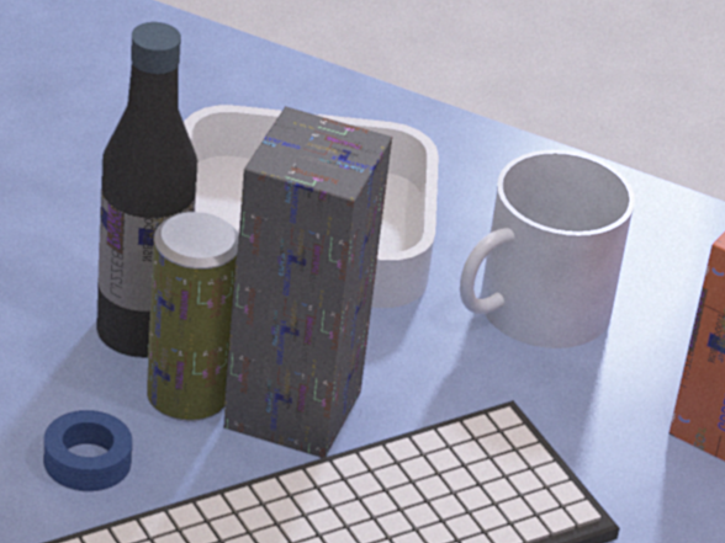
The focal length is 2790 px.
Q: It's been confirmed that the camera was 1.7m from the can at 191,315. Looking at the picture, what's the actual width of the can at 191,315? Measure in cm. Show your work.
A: Distance from the camera = 170.0 cm (your figure)
Opposite edges: (151, 314), (231, 319)
Span in the image = √((231 − 151)² + (319 − 314)²) = 80 px
Physical span = distance from the camera × span in the image / focal length = 170.0 × 80 / 2790 = 4.9 cm
